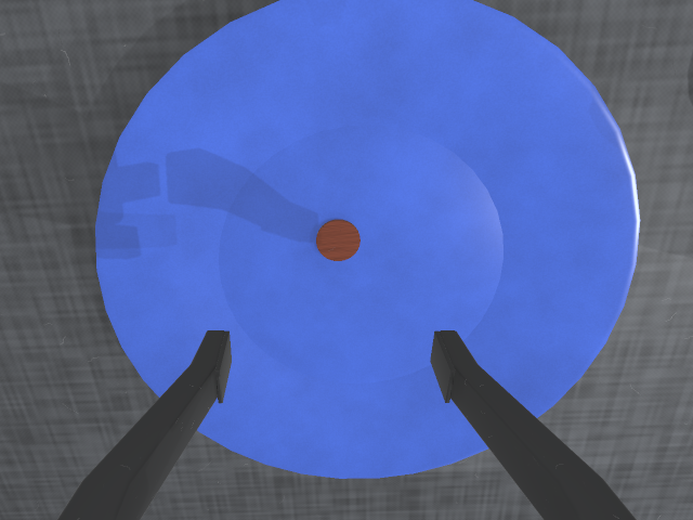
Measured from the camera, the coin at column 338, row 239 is 23.8 centimetres away.
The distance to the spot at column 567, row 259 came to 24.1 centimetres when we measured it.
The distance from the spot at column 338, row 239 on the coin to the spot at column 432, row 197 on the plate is 5 centimetres.
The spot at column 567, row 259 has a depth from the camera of 24.1 centimetres.
